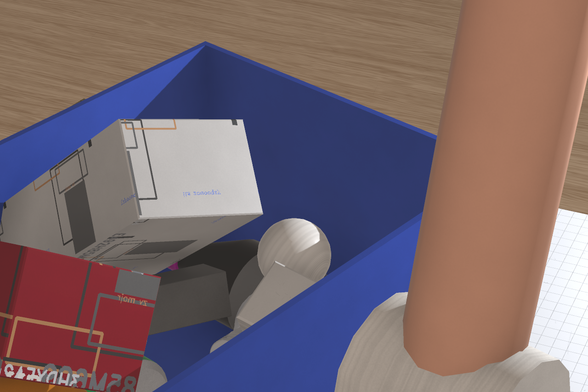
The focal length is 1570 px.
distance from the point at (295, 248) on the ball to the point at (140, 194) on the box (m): 0.118
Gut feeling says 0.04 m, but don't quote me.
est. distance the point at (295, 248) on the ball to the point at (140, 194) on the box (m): 0.118
